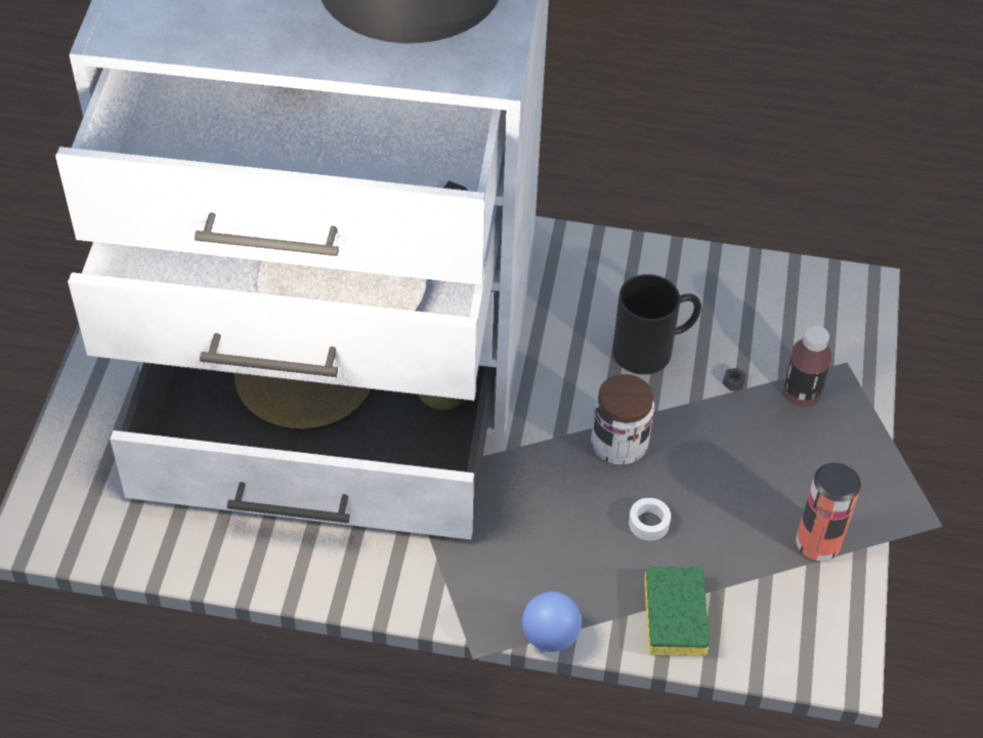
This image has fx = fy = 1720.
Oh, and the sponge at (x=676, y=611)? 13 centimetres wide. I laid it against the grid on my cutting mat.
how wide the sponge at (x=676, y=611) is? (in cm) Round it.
13

